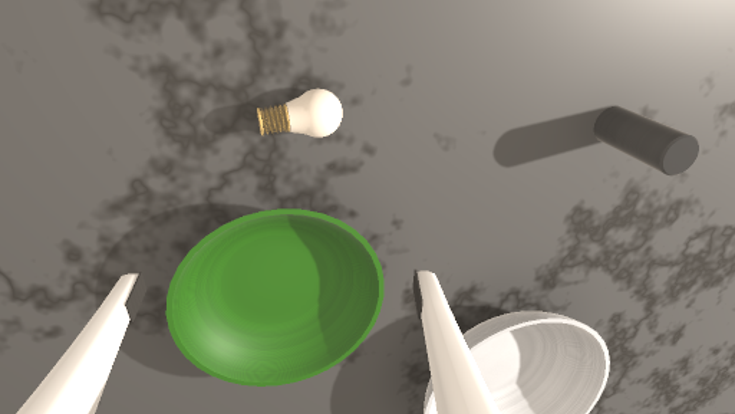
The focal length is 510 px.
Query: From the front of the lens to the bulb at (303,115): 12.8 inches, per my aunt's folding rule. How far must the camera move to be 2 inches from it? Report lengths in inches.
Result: 10.8 inches
